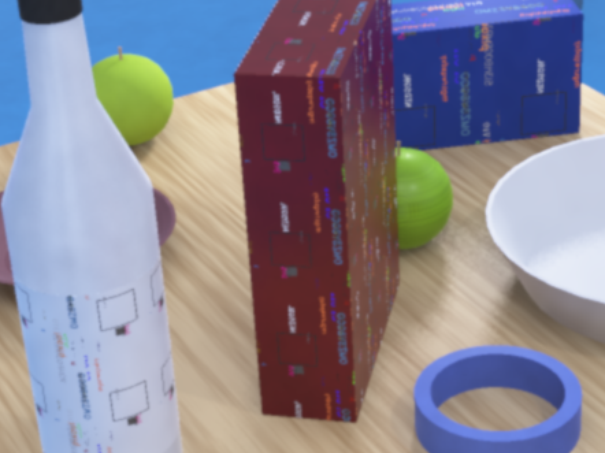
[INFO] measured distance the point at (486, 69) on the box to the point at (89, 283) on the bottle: 0.509 m
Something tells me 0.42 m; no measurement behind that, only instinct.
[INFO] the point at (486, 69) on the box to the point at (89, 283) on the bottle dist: 0.509 m
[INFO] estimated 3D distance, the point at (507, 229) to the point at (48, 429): 0.366 m
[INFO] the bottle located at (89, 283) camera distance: 0.798 m
